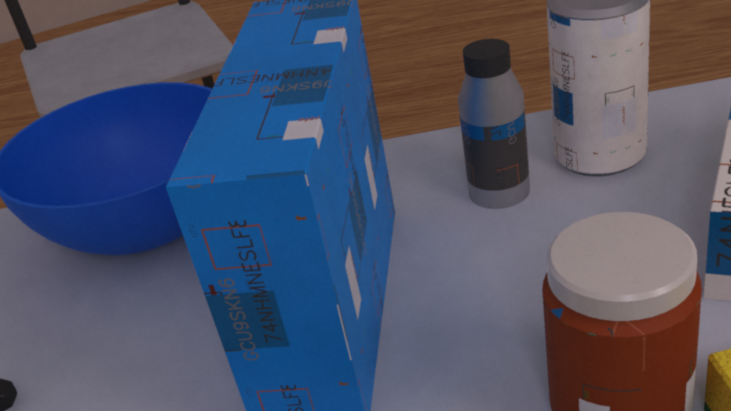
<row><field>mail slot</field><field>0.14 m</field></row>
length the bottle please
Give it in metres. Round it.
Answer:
approximately 0.11 m
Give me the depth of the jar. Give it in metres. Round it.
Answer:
approximately 0.42 m
